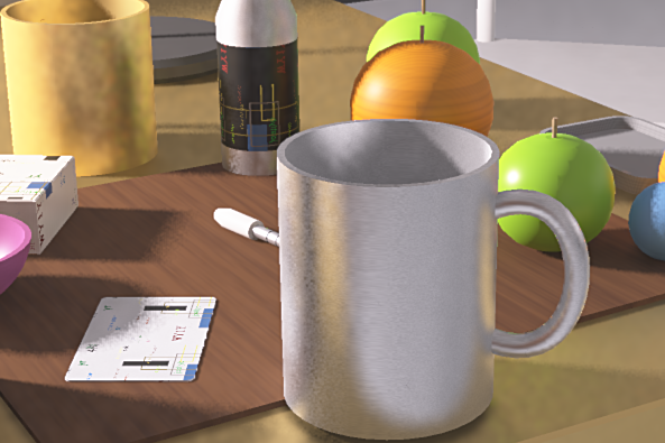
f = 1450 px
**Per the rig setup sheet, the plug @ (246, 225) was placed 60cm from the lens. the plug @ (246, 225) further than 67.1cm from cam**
No

